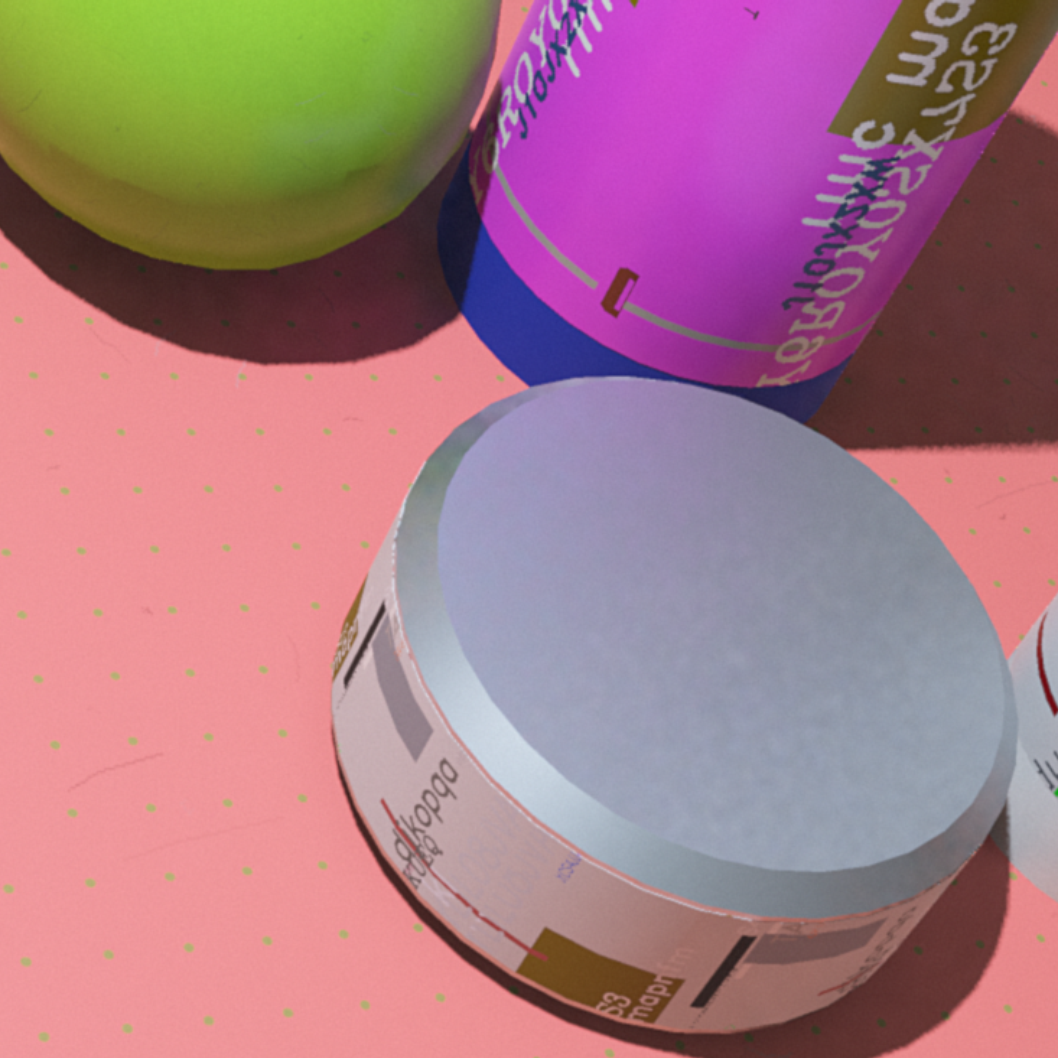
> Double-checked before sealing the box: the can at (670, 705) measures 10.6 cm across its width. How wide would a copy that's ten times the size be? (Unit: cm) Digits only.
106
